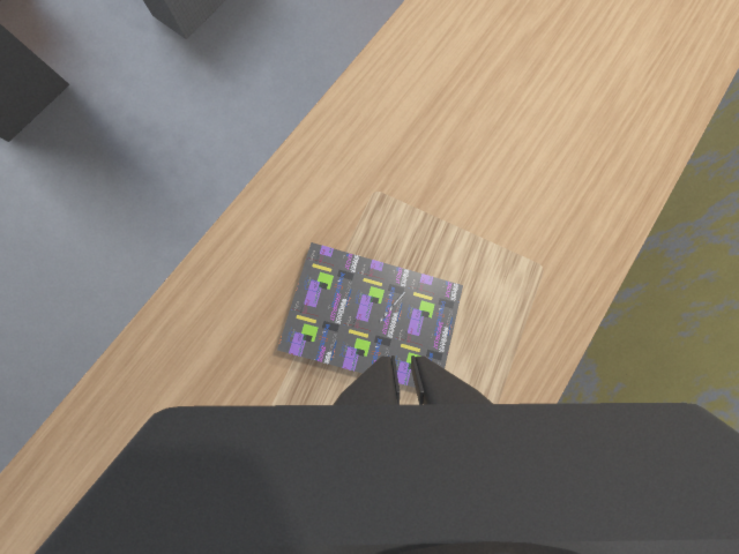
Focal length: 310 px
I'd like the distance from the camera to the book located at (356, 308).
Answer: ~414mm.
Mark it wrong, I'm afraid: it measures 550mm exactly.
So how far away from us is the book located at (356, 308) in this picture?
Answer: 550mm.
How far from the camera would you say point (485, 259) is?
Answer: ~615mm.
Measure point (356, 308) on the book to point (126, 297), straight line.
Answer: ~1610mm.
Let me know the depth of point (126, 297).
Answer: ~1589mm.
